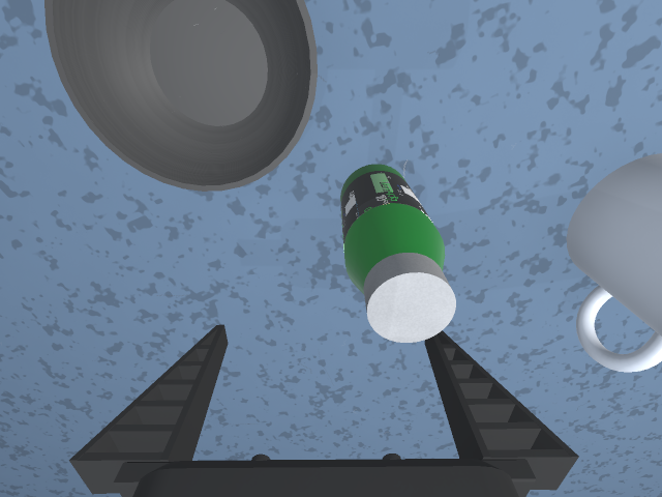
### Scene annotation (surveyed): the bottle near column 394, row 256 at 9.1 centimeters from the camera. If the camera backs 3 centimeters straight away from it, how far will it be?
It works out to 12.1 centimeters.

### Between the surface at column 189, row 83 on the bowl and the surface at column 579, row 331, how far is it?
21.6 centimeters

